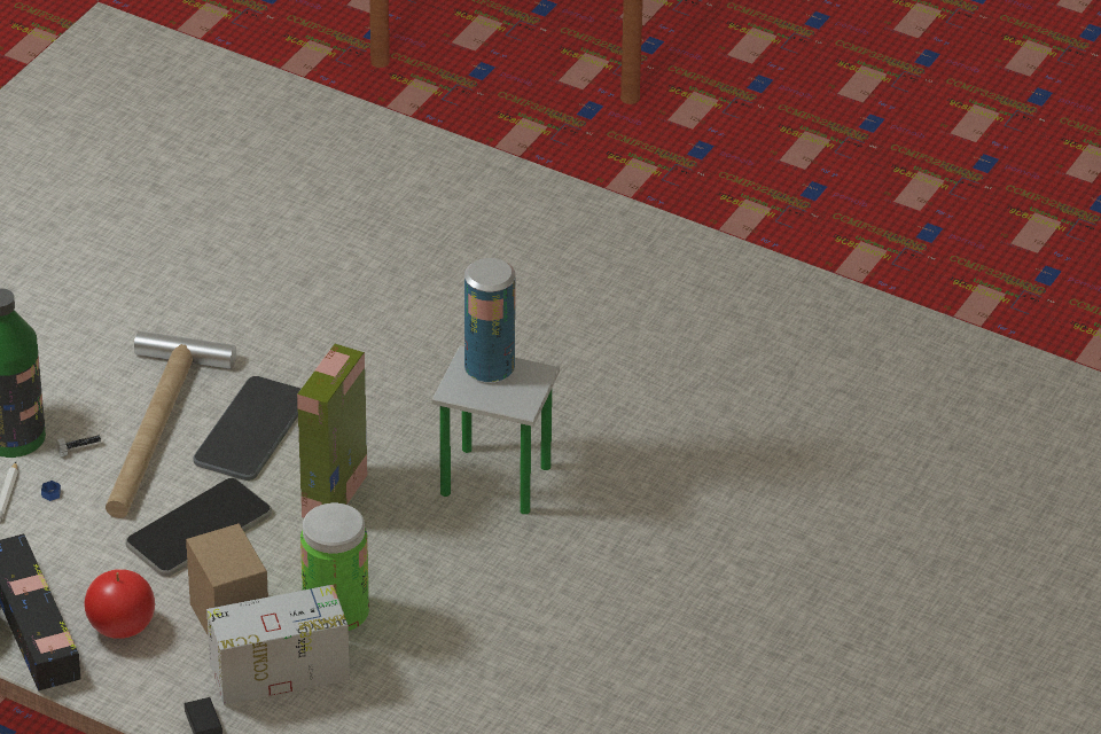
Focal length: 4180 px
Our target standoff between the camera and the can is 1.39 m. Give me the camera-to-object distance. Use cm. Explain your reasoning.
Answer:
Actual size ≈ 5.1 cm
Opposite edges: (465, 320), (514, 320)
Apparent size = 514 − 465 = 49 px
Depth = focal length × actual size / apparent size = 4180 × 5.1 / 49 = 435.1 cm
